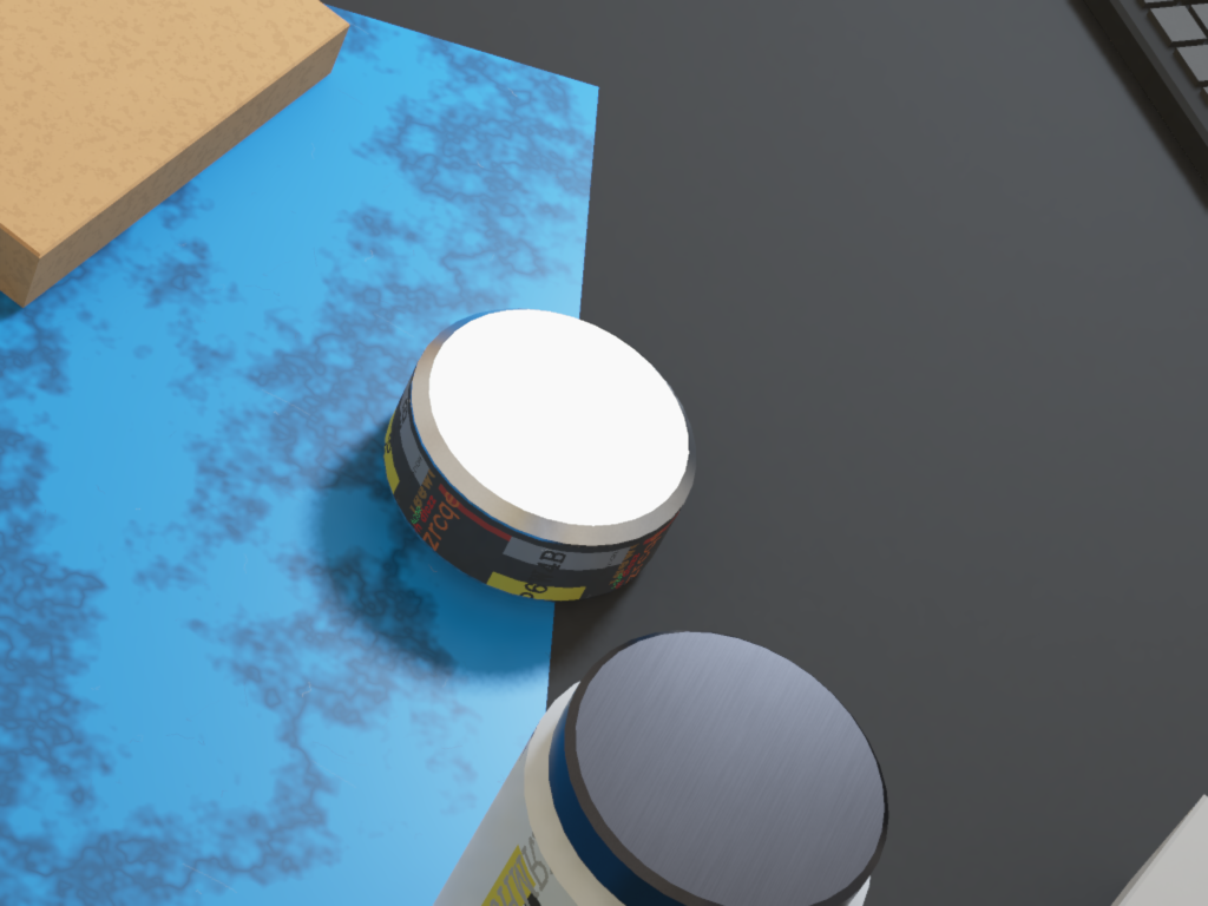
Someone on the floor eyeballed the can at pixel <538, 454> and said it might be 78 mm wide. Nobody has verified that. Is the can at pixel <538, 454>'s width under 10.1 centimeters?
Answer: yes
